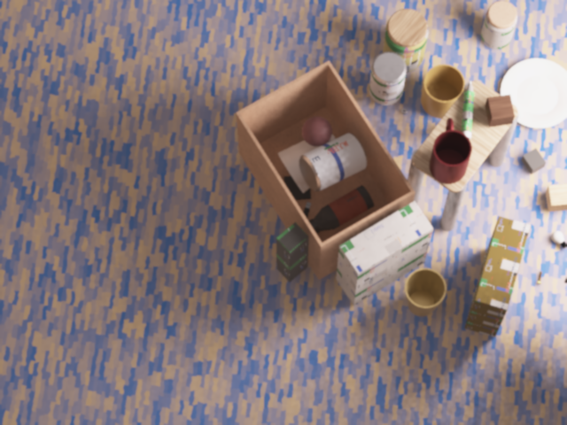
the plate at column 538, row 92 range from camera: 3.66 m.
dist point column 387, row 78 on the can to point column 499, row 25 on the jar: 0.25 m.
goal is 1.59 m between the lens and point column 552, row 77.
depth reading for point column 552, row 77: 3.67 m.
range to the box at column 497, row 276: 3.34 m.
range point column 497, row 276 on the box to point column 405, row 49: 0.51 m.
